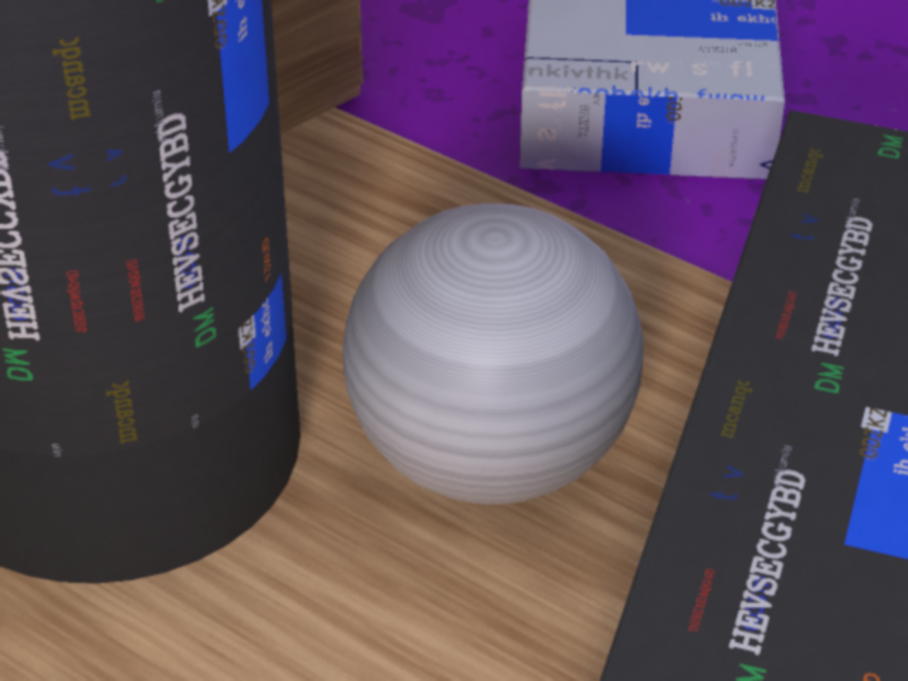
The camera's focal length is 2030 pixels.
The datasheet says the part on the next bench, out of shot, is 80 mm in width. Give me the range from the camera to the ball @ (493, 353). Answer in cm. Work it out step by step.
Physical size ≈ 6.5 cm
Edges: (386, 459), (598, 247)
Size in pixels = √((598 − 386)² + (459 − 247)²) = 300 px
Depth = focal length × physical size ÷ size in pixels = 2030 × 6.5 ÷ 300 = 44.0 cm
